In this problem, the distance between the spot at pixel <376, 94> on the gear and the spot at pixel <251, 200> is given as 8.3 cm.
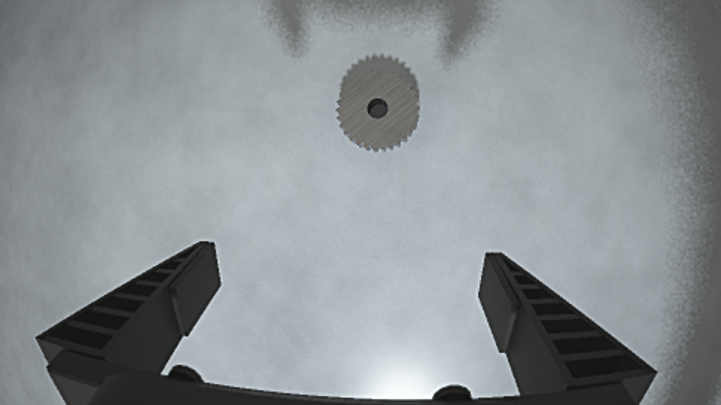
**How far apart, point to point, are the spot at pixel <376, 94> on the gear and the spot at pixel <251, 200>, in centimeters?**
8.3 cm

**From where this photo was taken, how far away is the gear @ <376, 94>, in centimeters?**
17.2 cm

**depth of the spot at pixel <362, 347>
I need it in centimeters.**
19.2 cm

